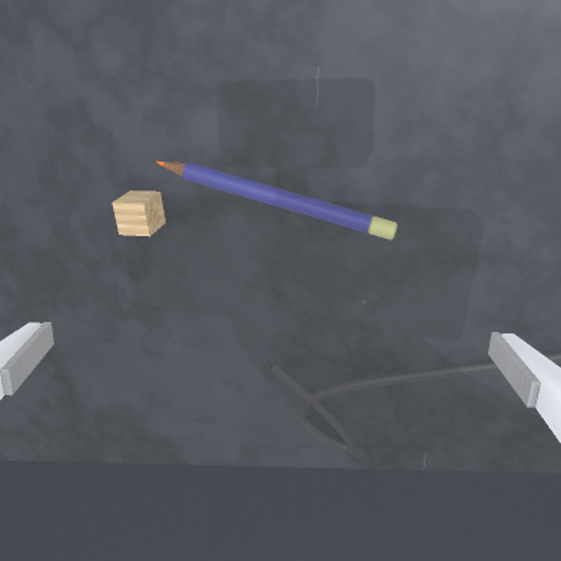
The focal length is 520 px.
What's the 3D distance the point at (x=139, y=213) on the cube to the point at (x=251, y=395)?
Roughly 15.8 cm.
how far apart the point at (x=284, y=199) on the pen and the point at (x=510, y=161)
Roughly 11.8 cm.
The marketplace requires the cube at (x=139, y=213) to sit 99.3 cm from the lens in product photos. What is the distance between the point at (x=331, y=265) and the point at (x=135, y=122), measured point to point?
Roughly 14.5 cm.
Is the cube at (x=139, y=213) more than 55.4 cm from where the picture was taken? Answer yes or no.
No.
